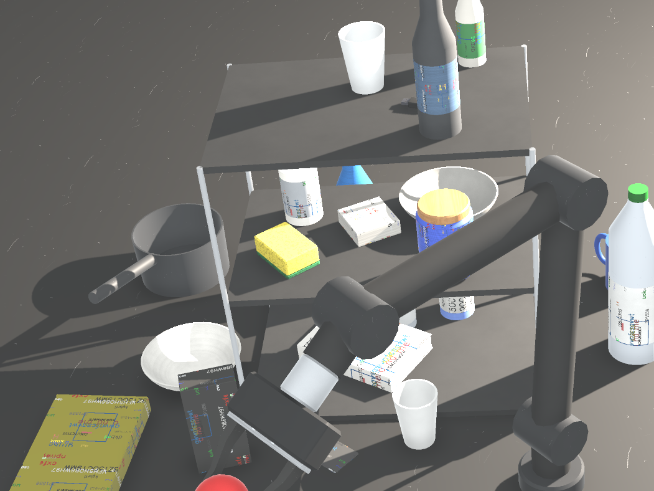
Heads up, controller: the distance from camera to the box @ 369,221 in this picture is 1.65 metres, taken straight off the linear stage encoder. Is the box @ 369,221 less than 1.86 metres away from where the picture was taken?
yes
